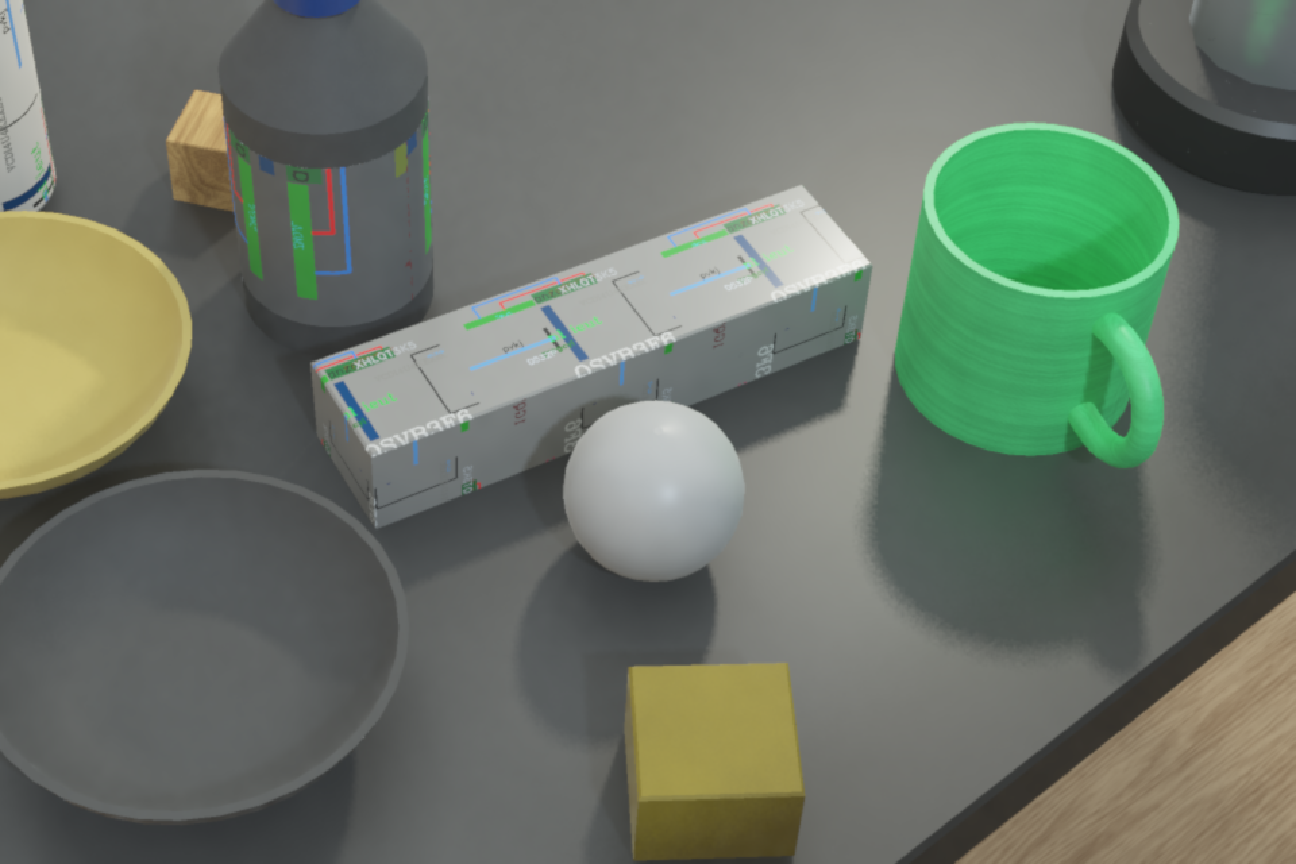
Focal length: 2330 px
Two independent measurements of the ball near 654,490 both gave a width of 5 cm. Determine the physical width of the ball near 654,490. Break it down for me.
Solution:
Real span: about 5.0 cm (your figure)
So the width is 5.0 cm.
